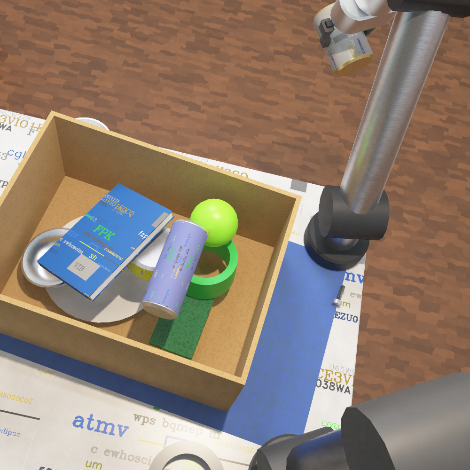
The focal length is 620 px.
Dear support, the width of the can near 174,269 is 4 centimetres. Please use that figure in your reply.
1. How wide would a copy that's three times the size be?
12 centimetres
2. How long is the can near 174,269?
10.6 centimetres
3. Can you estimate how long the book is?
13.3 centimetres
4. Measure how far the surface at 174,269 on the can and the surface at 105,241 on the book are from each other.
9.5 centimetres
